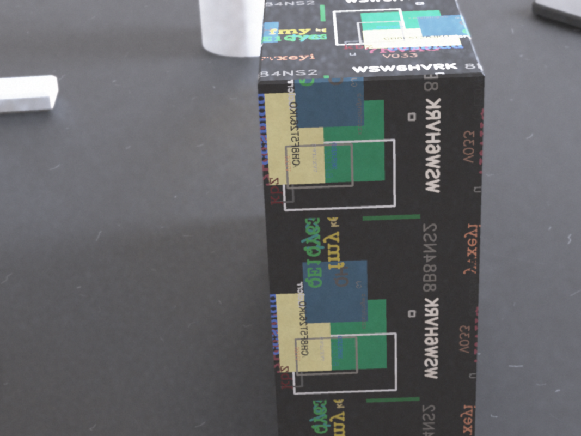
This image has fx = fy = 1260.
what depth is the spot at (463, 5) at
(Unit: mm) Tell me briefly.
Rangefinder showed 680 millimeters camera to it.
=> 680 millimeters.
